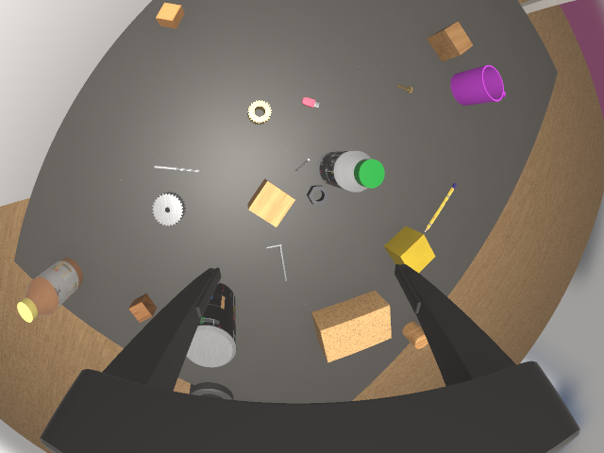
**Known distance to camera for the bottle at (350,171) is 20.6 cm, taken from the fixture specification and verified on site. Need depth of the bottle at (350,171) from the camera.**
20.6 cm

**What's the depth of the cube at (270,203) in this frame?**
24.4 cm

